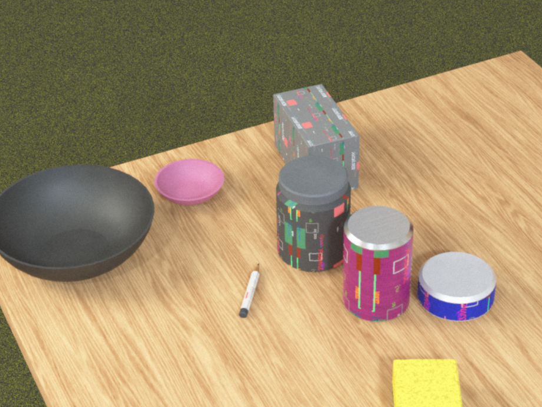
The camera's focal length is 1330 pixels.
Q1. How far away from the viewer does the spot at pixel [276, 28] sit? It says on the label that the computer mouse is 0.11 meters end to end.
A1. 3.29 meters

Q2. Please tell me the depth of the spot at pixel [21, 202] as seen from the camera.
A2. 1.58 meters

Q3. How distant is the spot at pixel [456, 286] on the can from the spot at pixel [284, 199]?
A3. 0.21 meters

